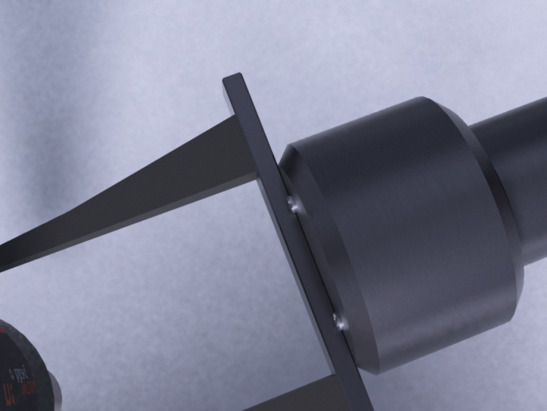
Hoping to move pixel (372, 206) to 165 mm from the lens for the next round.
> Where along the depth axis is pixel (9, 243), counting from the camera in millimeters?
256
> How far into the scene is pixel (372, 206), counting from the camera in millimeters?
231
